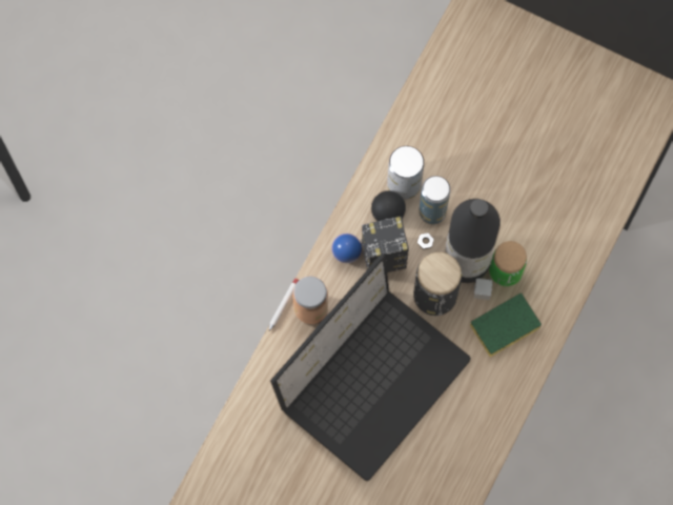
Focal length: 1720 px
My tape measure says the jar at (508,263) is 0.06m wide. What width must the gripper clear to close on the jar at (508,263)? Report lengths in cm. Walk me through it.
Real size ≈ 6.0 cm (from the question)
There's nothing to calculate: the width is 6.0 cm.
